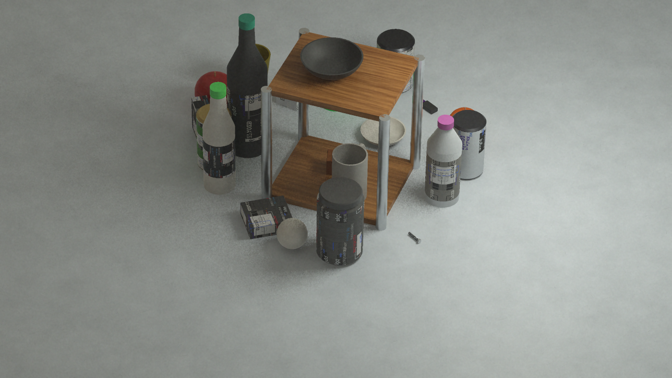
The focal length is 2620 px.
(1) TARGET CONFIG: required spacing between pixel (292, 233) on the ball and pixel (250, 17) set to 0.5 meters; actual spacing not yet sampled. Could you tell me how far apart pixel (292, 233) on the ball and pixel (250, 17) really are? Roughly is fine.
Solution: about 0.4 meters
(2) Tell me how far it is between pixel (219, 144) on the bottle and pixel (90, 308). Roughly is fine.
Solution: about 0.4 meters
